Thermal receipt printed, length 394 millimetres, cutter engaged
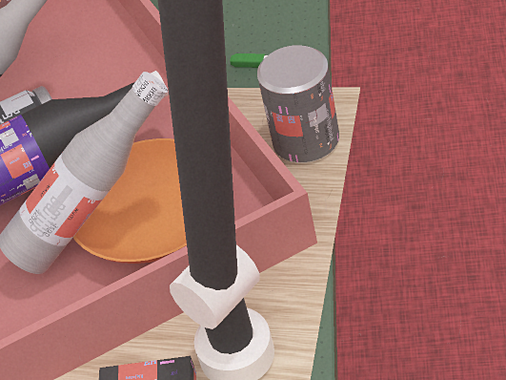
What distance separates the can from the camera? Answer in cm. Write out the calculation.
Physical size ~ 7.1 cm
Opposite edges: (265, 110), (332, 97)
Size in the image = sqrt((332 - 265)**2 + (110 - 97)**2) = 68 px
Focal length ~ 1140 px
Distance = focal length * physical size / size in the image = 1140 * 7.1 / 68 = 119.0 cm
